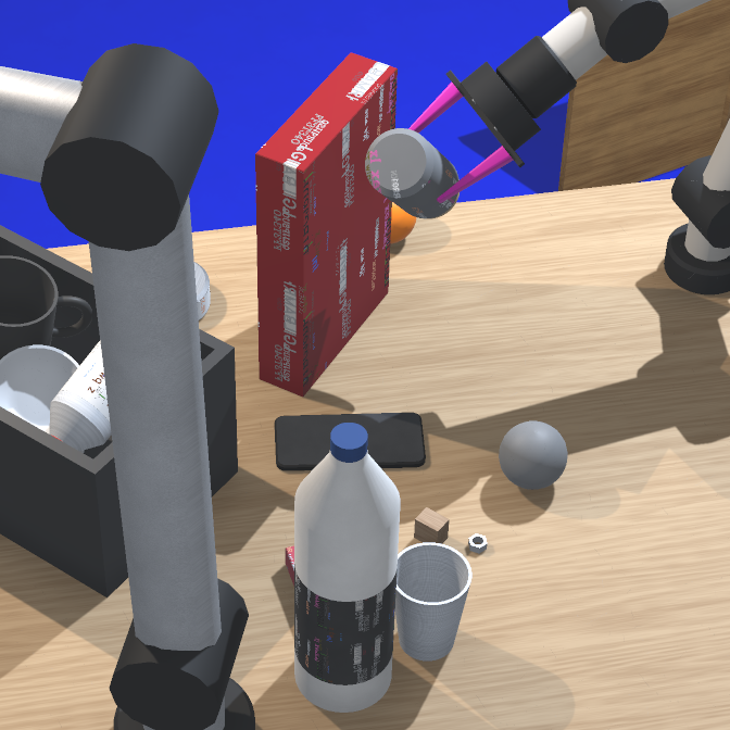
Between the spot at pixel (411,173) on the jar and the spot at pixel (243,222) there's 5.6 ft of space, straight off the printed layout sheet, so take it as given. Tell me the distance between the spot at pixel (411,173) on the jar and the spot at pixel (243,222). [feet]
5.6 ft.
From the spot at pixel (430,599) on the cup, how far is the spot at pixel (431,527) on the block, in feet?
About 0.3 ft.
